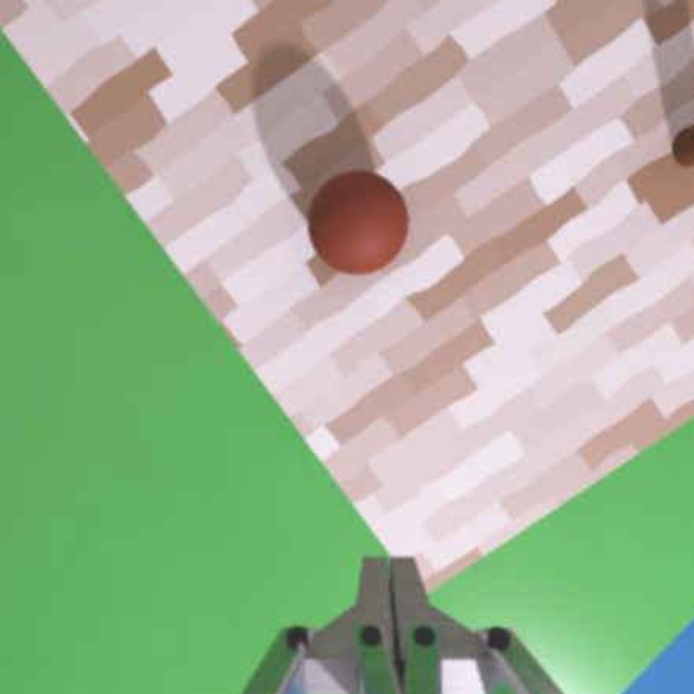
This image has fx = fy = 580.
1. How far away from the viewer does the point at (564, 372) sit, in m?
Around 0.285 m.
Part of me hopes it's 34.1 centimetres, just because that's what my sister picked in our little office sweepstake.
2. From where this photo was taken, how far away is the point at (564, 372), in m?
Around 0.285 m.
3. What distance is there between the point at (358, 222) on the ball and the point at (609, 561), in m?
Around 0.22 m.
